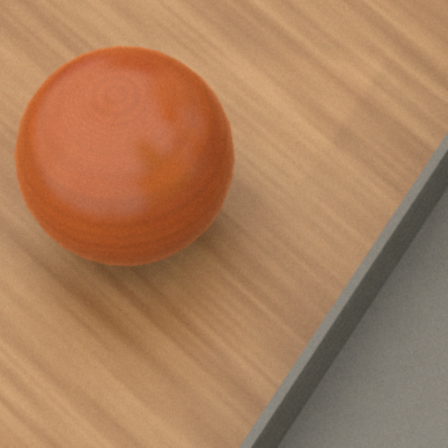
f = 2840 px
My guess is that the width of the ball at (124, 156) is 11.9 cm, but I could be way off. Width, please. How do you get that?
Depth ≈ 72.2 cm
Endpoints: (37, 221), (211, 90)
Size in pixels = √((211 - 37)² + (221 - 90)²) = 218 px
True size = depth · size in pixels / focal length = 72.2 · 218 / 2840 = 5.5 cm
